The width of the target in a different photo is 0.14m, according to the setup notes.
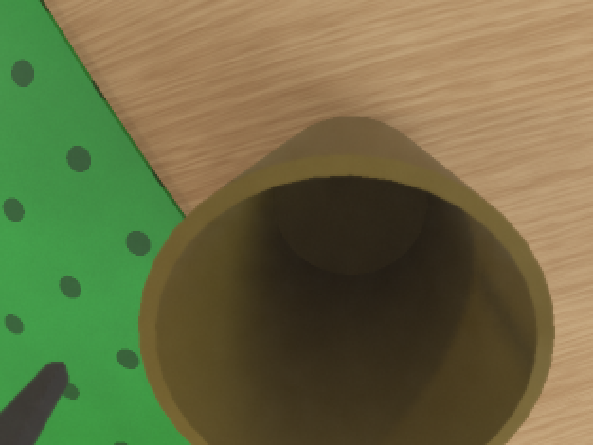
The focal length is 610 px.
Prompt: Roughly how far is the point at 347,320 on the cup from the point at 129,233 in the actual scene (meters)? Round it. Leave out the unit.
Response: 0.07

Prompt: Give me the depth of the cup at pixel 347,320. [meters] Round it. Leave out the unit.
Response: 0.15

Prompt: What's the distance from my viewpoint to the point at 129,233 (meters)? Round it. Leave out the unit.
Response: 0.17

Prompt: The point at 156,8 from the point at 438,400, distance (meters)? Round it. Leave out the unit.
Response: 0.12

